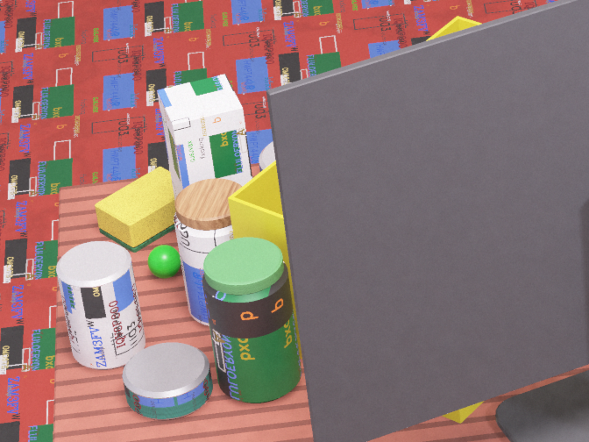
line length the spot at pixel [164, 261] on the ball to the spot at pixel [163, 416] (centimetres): 23
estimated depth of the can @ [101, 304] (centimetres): 262
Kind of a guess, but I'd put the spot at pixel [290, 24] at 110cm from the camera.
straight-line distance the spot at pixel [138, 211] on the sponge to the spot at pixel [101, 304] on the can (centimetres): 22
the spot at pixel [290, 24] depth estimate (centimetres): 473
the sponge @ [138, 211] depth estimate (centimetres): 283
